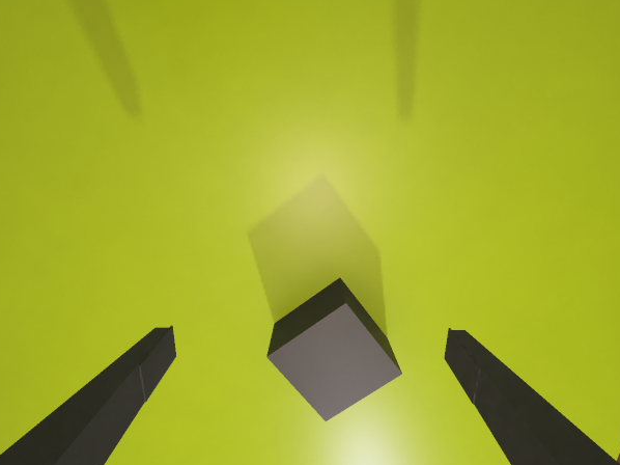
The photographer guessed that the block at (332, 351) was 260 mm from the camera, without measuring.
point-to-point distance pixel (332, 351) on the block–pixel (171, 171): 120 mm
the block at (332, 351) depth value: 149 mm
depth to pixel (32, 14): 145 mm
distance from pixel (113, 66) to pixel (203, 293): 119 mm
